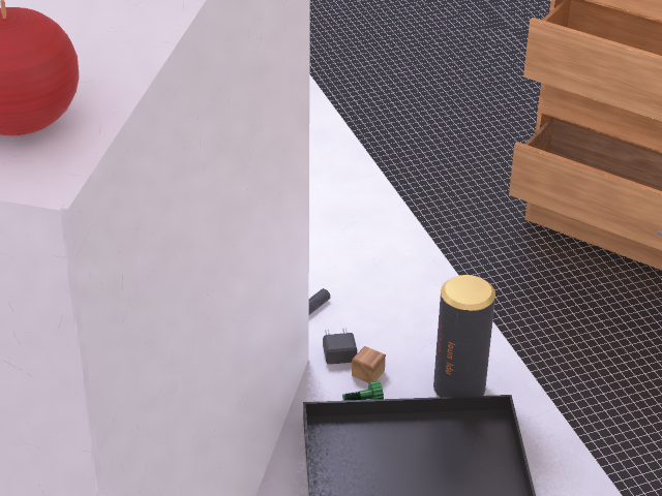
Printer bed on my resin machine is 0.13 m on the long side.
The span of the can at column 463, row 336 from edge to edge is 0.05 m.
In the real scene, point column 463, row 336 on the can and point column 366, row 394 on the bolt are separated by 0.12 m, point to point.
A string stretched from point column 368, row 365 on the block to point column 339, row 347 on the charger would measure 0.04 m.
